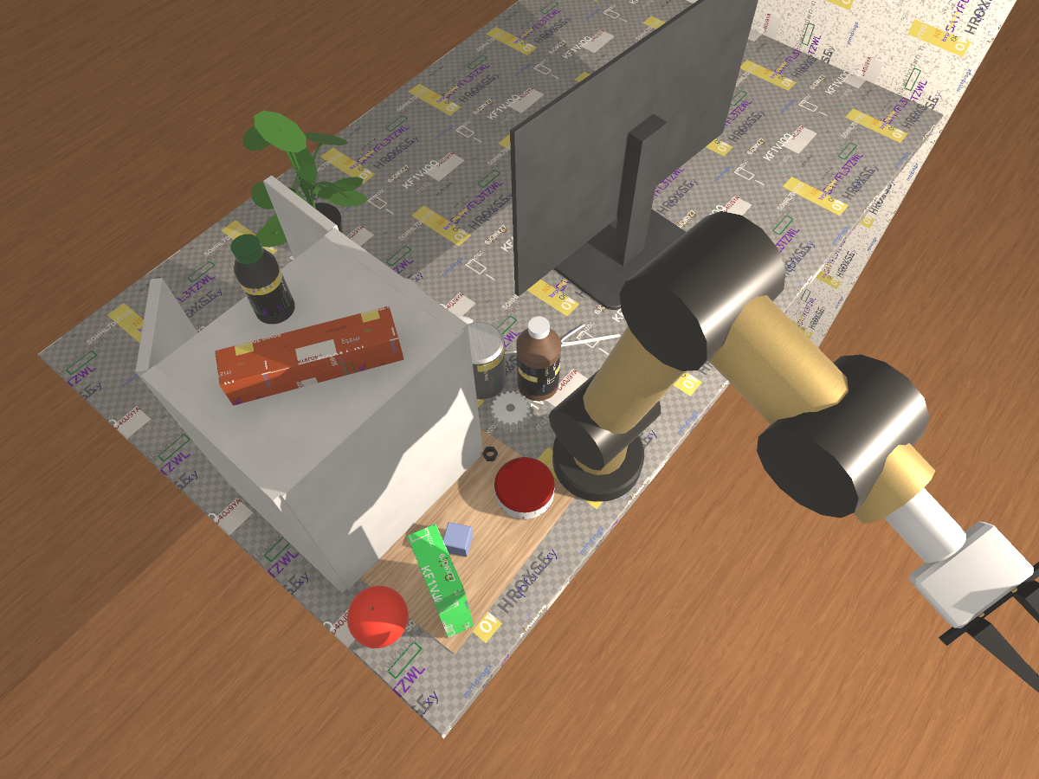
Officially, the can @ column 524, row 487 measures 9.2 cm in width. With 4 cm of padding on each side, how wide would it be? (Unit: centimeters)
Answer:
17.2 cm
